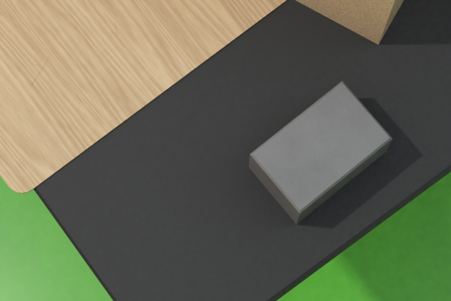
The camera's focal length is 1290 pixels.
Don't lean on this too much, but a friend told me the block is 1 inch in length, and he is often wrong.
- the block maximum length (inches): 3
